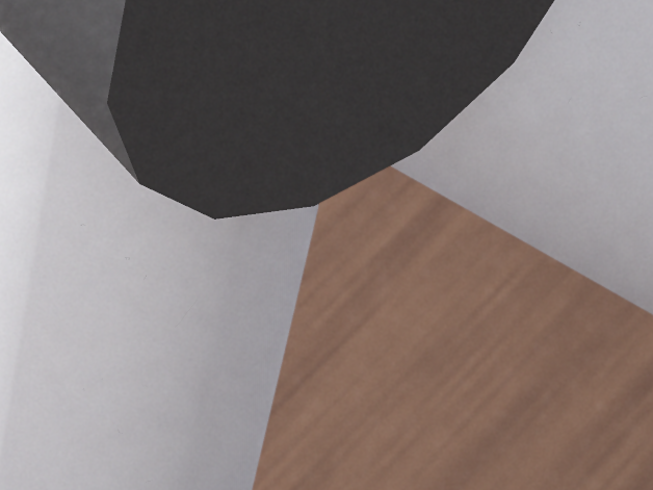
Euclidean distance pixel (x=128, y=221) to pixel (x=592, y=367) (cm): 33.2
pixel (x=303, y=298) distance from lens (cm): 93.8
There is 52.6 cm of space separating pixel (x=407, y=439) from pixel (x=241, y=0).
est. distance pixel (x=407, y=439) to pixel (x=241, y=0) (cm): 52.6
